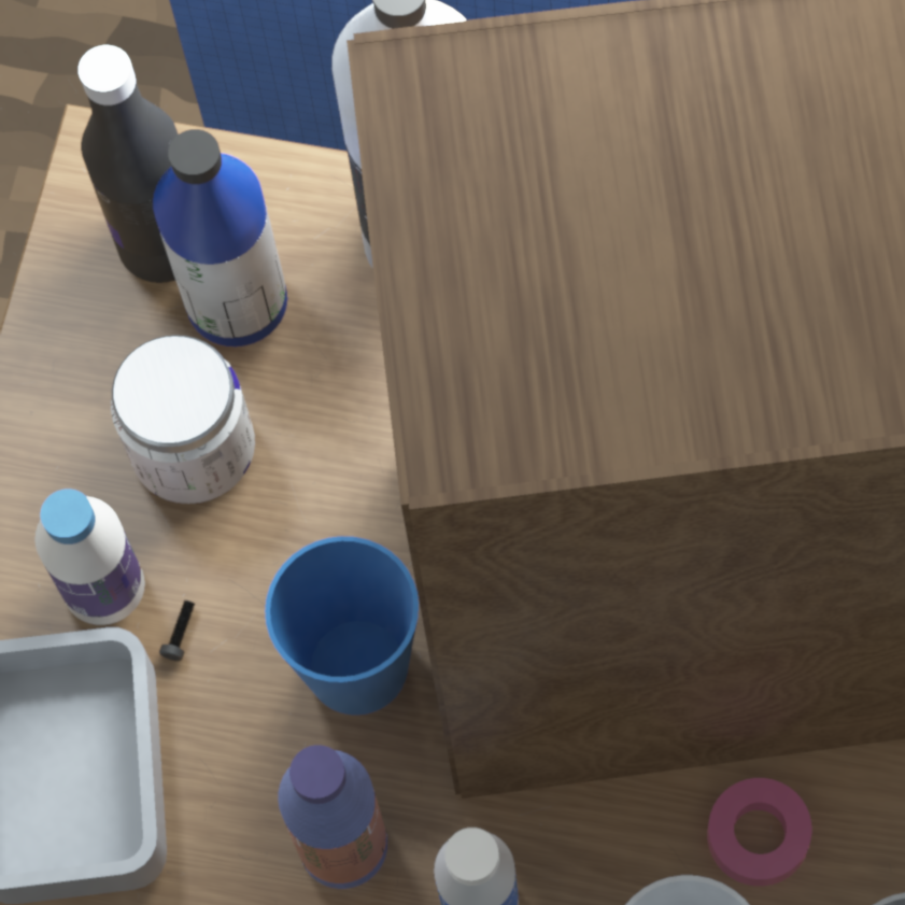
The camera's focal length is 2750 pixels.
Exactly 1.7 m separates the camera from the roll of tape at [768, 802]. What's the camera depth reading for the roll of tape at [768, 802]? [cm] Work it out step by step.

Depth ≈ 170.0 cm (given)
Answer: 170.0 cm
